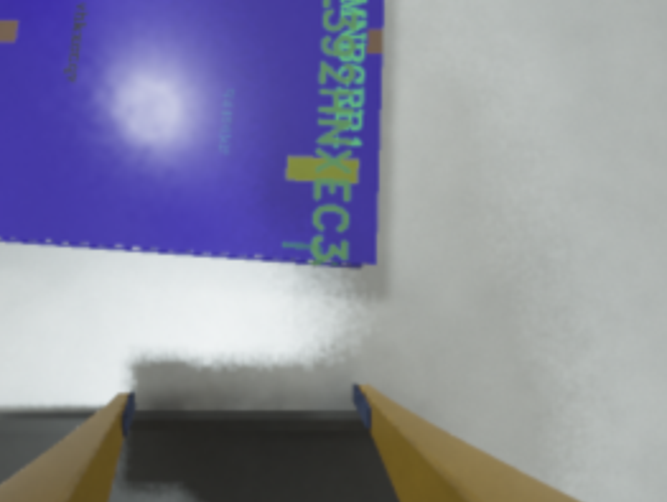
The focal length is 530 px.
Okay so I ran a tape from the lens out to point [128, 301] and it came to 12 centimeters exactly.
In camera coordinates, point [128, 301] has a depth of 12 centimeters.
